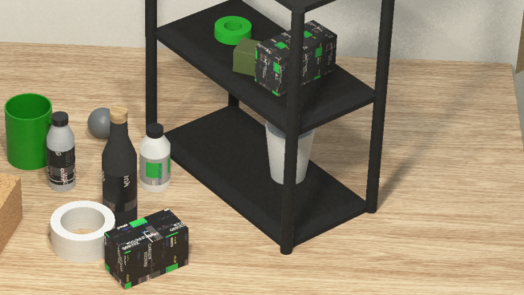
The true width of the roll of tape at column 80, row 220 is 0.09 m.
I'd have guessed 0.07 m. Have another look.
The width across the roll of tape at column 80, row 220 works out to 0.09 m.
